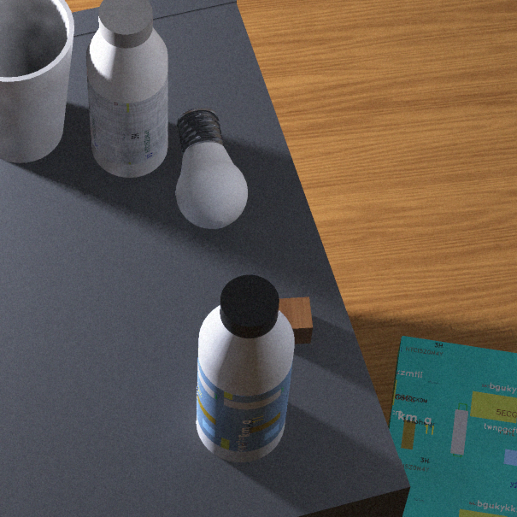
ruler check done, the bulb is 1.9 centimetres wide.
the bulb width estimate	1.9 centimetres.
